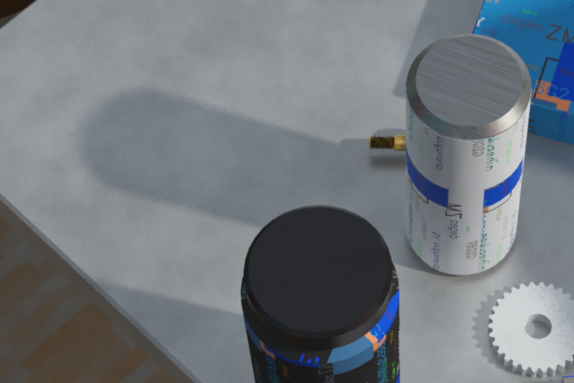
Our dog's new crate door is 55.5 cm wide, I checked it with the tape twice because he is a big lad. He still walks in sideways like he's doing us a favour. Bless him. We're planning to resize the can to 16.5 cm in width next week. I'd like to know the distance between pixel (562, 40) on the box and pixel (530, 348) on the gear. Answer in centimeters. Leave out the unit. 15.9
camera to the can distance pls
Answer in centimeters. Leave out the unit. 77.9
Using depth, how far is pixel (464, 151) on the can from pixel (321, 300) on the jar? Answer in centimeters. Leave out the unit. 9.8
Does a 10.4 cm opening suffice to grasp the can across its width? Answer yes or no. yes
